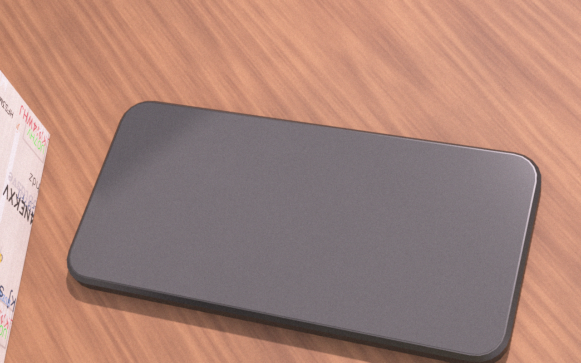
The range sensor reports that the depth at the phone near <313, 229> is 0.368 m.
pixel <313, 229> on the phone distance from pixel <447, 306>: 0.053 m.
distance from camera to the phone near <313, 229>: 0.368 m.
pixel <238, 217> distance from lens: 0.376 m.
